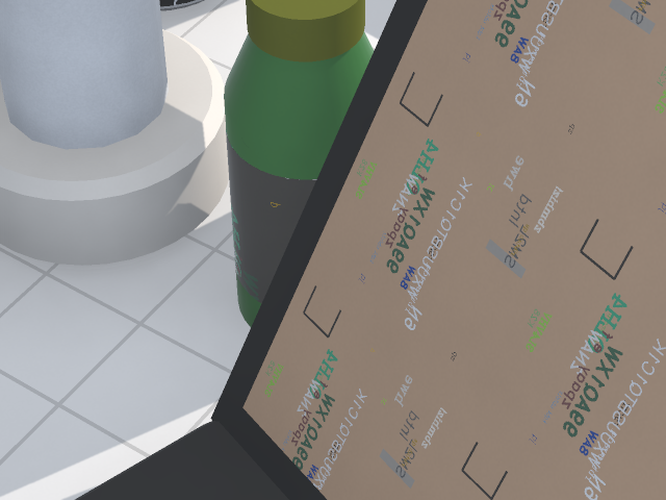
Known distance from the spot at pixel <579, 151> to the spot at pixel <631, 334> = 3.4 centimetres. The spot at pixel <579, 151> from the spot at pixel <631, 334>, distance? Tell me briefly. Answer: 3.4 centimetres
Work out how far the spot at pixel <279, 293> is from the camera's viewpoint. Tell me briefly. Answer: That's 34 centimetres.
